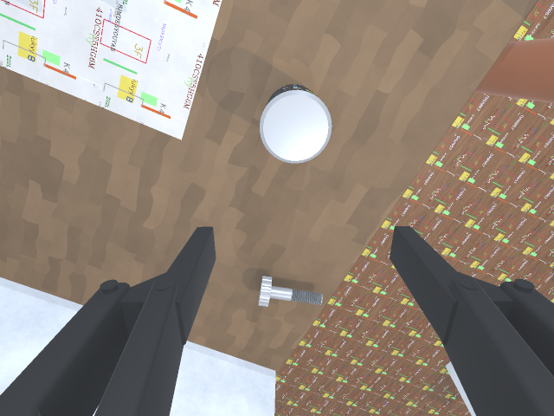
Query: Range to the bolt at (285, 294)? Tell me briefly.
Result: It's roughly 50 centimeters from the lens.
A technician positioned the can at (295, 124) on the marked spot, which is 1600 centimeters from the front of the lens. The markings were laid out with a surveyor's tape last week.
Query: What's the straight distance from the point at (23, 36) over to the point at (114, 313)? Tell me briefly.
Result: ~46.9 centimeters
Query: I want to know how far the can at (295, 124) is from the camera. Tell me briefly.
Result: It looks closer to 30.8 centimeters, so I'd double-check that 1600 centimeters.
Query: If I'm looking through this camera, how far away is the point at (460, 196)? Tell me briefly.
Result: Roughly 121.5 centimeters.
